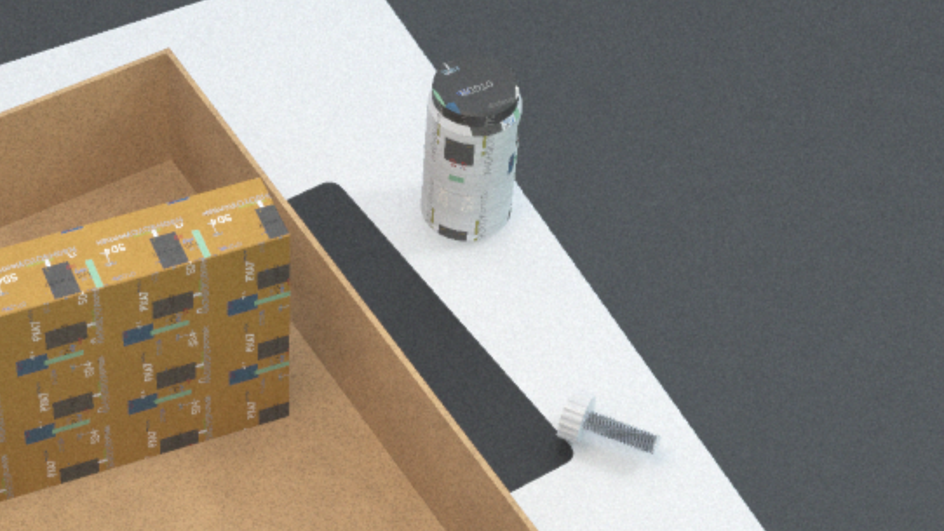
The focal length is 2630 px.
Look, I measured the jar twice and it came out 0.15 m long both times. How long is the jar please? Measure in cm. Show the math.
Real size ≈ 15.0 cm (given)
There's nothing to calculate: the length is 15.0 cm.
